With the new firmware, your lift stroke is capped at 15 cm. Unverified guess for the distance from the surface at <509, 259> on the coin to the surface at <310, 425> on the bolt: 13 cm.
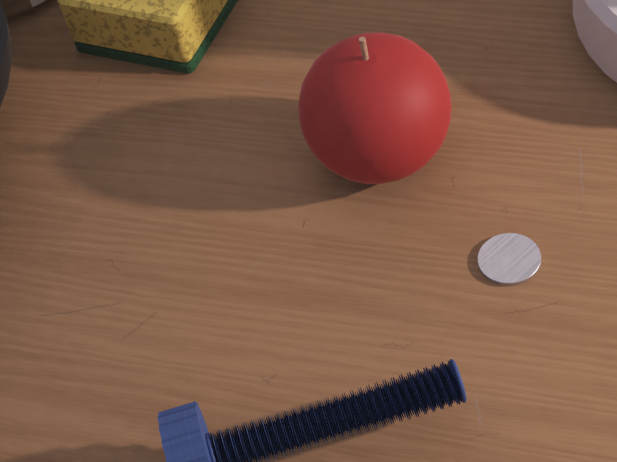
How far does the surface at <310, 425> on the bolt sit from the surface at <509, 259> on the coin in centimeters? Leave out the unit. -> 10.8
